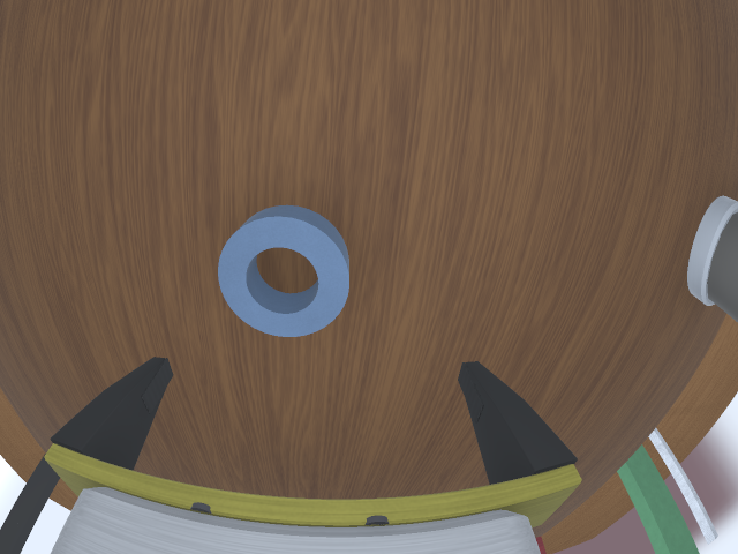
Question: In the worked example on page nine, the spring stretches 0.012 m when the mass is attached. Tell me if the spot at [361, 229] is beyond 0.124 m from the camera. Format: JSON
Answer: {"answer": true}

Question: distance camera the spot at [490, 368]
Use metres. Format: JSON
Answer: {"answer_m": 0.191}

